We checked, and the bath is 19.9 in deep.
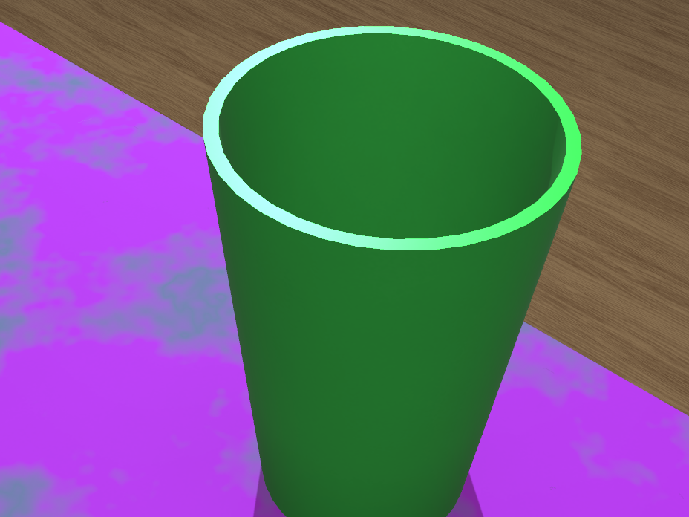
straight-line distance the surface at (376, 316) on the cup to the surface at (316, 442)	1.9 in
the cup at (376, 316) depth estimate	8.6 in
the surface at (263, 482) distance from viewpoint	11.7 in
